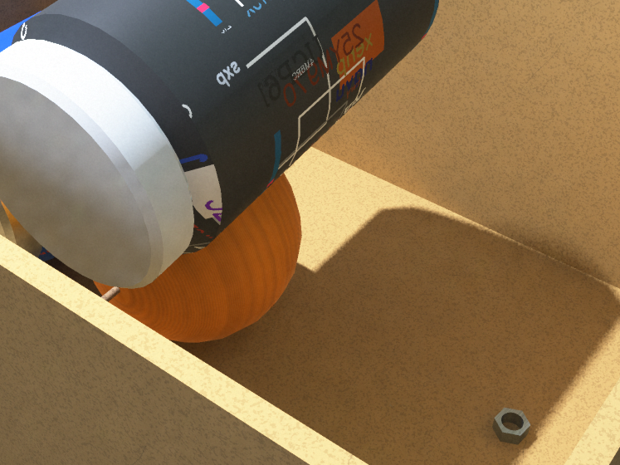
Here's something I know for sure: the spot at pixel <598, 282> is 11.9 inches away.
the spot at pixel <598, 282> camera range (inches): 11.9
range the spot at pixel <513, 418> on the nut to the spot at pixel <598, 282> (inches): 2.5
